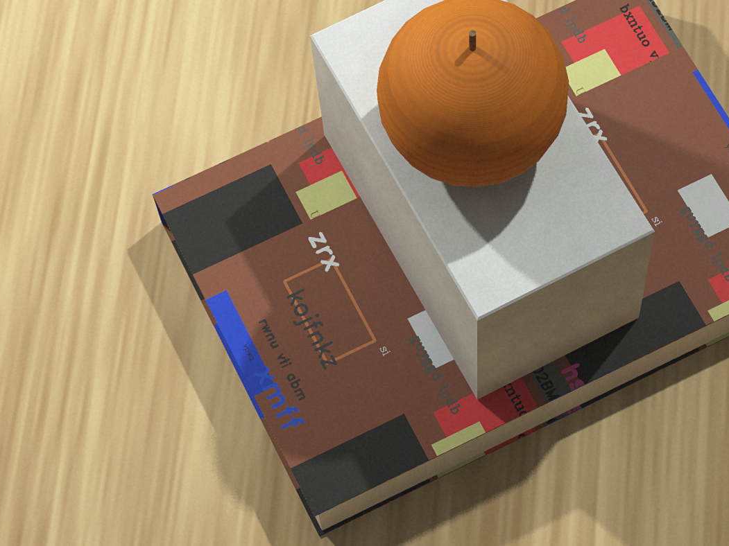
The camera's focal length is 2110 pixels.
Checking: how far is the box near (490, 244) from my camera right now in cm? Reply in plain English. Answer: The range from the camera to the box near (490, 244) is 76.7 cm.
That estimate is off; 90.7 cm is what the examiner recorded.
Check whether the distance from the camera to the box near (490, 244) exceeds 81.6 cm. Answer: Yes
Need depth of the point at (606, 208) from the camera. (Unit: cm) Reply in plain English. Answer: The scene depth at the point at (606, 208) is 91.1 cm.
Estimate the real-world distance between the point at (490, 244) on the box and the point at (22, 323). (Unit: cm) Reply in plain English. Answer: Taking depth into account, the point at (490, 244) on the box and the point at (22, 323) are 26.8 cm apart.
